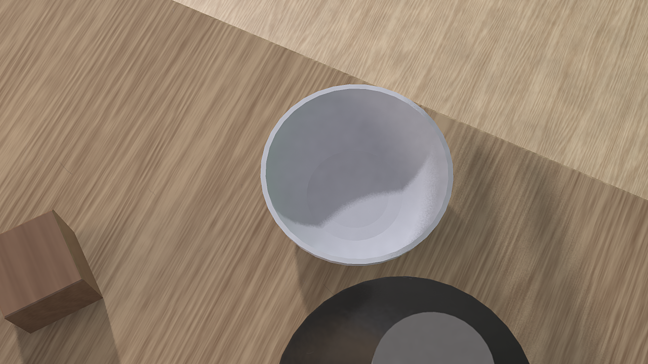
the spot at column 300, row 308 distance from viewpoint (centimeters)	53
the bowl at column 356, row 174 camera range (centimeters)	56
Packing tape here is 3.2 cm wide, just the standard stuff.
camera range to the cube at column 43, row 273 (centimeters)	49
